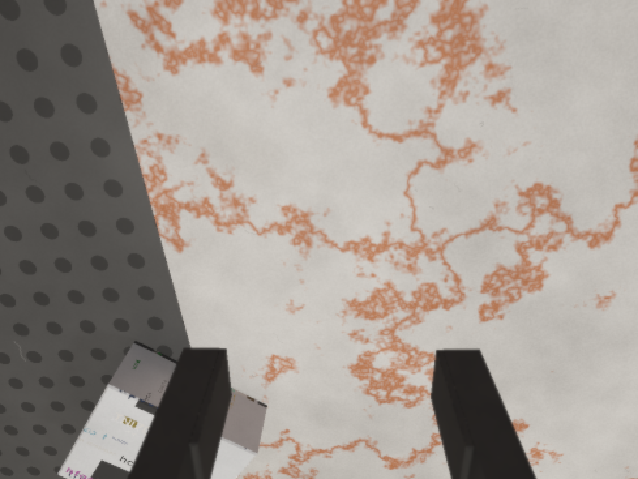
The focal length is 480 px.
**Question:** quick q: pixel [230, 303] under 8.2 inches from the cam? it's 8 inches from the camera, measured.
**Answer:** yes

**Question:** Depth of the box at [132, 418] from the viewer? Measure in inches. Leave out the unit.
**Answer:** 7.8

